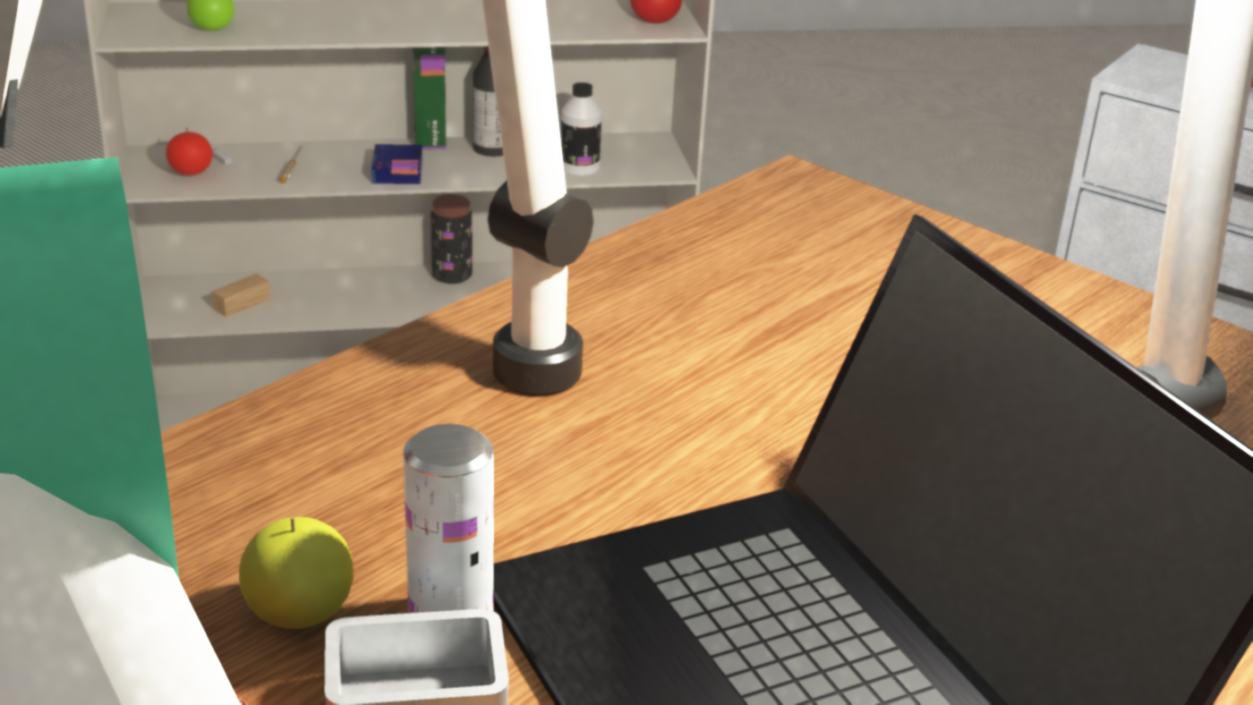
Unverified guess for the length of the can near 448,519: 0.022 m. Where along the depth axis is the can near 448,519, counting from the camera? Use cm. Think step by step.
Real span ≈ 11.5 cm
Opposite edges: (447, 424), (452, 610)
Span in the image = √((452 - 447)² + (610 - 424)²) = 186 px
Focal length ≈ 1570 px
Distance = focal length · real span / span in the image = 1570 · 11.5 / 186 = 97.1 cm
